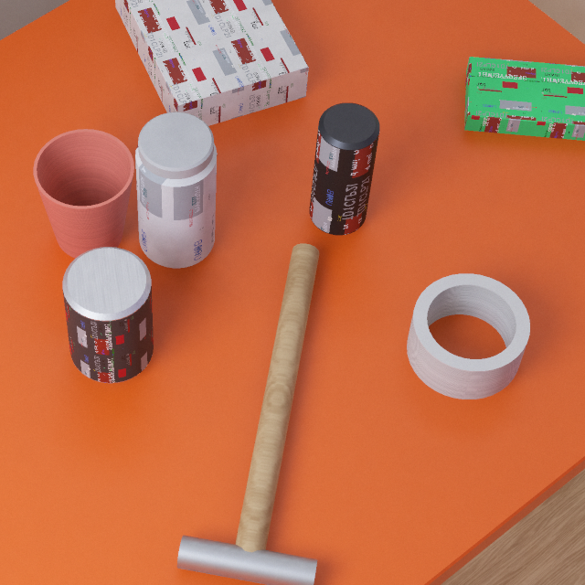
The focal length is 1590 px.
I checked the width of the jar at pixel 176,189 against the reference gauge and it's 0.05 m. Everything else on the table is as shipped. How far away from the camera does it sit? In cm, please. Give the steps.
True size ≈ 5.0 cm (your figure)
Opposite edges: (137, 190), (215, 190)
Size in pixels = 215 - 137 = 78 px
Depth = focal length × true size / size in pixels = 1590 × 5.0 / 78 = 101.9 cm
